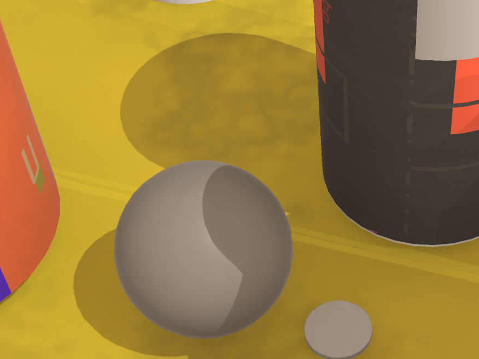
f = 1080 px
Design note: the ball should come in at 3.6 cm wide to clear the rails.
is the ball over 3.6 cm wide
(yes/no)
Yes.
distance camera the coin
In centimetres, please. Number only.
30.5
